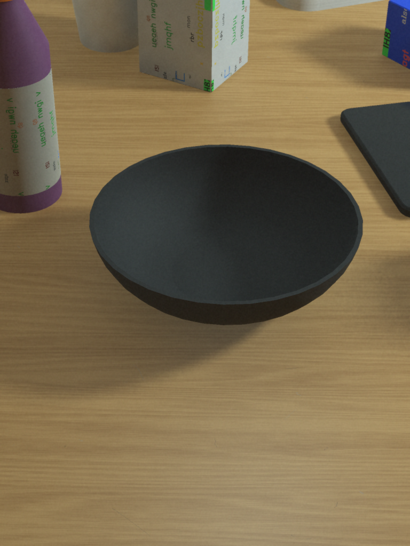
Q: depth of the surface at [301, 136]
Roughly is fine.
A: Looks like 0.84 meters.
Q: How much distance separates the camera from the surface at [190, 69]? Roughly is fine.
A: Around 0.89 meters.
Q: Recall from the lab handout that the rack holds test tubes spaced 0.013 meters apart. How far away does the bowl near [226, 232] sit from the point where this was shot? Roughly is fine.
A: The depth is 0.73 meters.
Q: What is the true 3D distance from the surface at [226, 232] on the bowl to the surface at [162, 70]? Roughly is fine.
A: 0.23 meters
